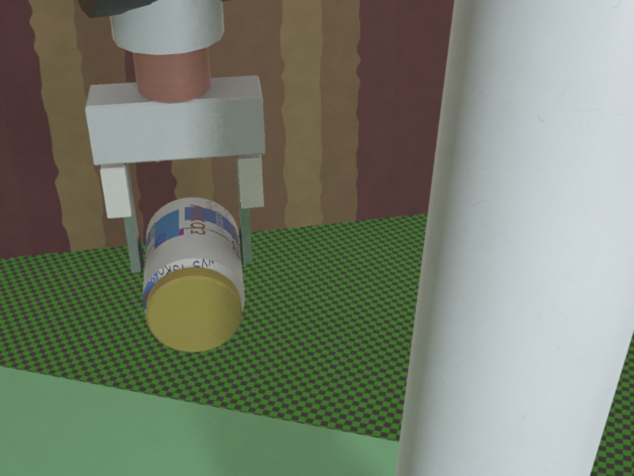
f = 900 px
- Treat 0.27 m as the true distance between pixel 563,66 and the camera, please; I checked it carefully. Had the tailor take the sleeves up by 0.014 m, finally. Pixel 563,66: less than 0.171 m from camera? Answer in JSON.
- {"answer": false}
